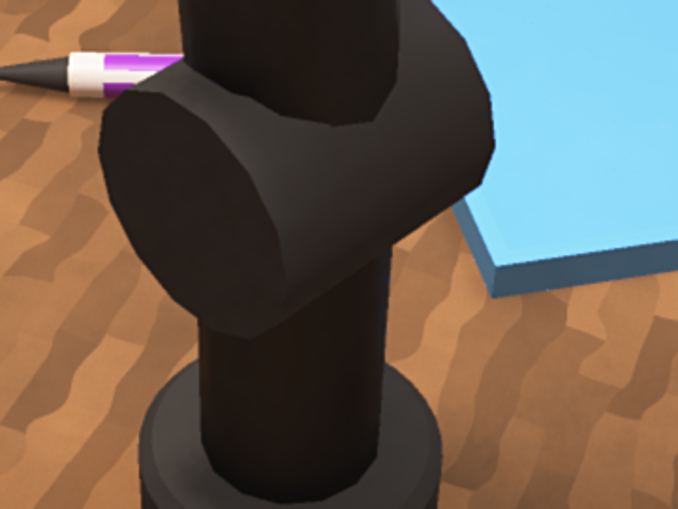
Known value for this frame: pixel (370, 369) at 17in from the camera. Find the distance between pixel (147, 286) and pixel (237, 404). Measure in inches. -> 5
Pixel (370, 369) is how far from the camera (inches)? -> 17
